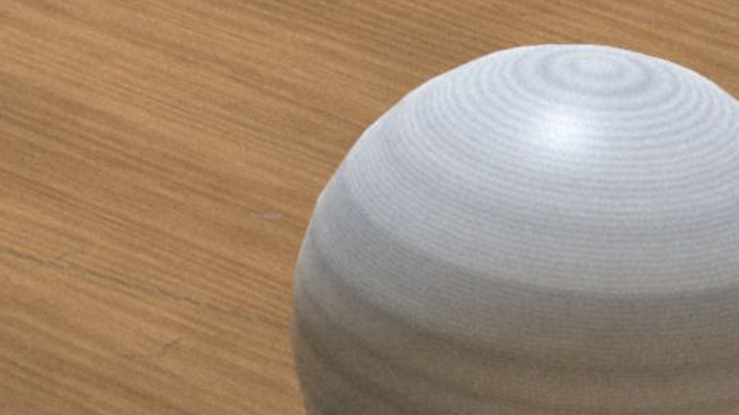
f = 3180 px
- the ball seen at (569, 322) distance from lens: 34.1cm
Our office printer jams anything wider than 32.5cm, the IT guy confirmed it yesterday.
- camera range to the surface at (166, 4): 54.1cm
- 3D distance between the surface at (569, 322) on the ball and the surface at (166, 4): 21.3cm
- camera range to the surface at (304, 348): 36.3cm
